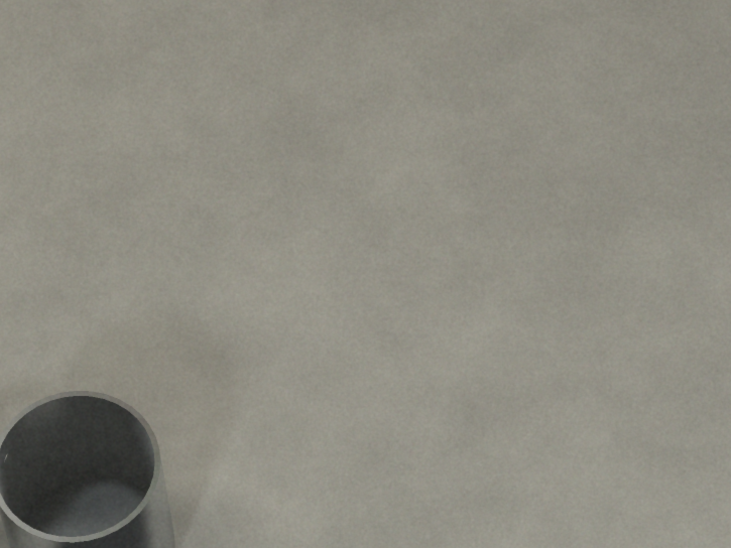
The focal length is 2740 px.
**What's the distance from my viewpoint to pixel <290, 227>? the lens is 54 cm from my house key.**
Depth: 159 cm.

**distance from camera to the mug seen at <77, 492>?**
Roughly 150 cm from the viewpoint.

